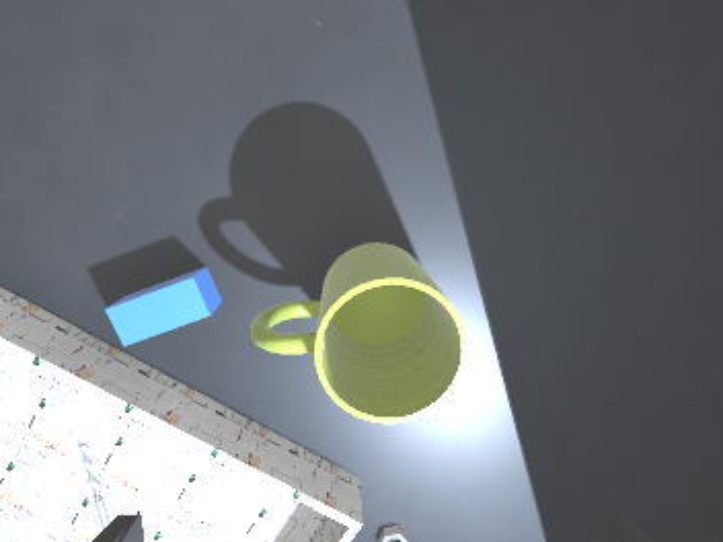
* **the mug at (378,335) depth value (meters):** 0.361
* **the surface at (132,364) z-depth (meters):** 0.353
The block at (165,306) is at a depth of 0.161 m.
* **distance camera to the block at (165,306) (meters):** 0.161
